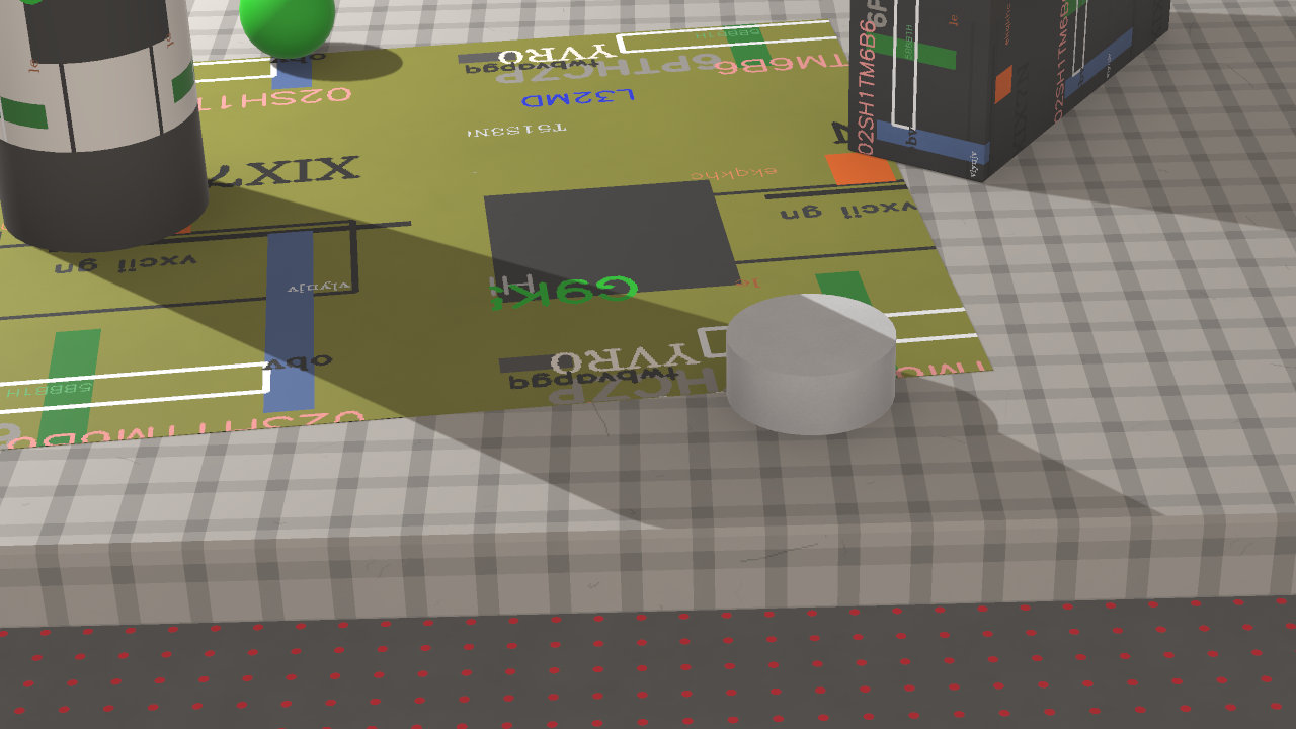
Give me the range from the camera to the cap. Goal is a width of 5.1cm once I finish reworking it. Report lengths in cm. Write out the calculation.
Physical size ≈ 5.3 cm
Edges: (726, 364), (895, 364)
Apparent size = 895 - 726 = 169 px
Focal length ≈ 2590 px
Depth = focal length × physical size / apparent size = 2590 × 5.3 / 169 = 81.2 cm
